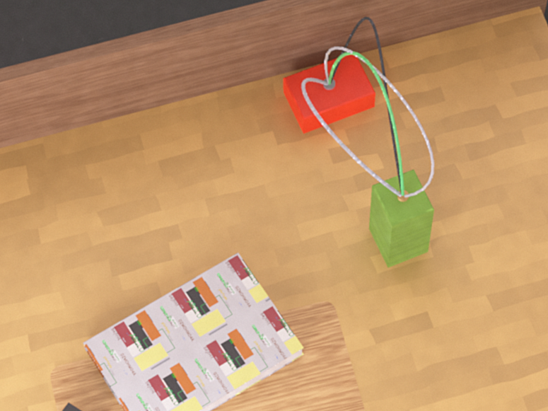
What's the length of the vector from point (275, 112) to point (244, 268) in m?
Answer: about 0.26 meters
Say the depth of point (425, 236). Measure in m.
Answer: about 2.41 meters
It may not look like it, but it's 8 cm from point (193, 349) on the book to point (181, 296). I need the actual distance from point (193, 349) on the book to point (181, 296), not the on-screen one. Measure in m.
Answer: 0.08 meters
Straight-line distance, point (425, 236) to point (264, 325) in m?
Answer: about 0.25 meters
